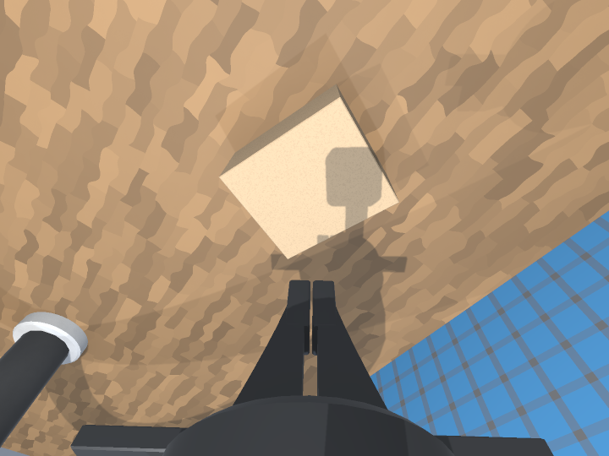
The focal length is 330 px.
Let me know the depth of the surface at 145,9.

257 millimetres

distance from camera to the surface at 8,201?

355 millimetres

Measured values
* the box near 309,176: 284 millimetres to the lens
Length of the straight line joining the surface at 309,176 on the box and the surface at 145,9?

202 millimetres

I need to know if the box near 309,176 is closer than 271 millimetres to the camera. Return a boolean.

false

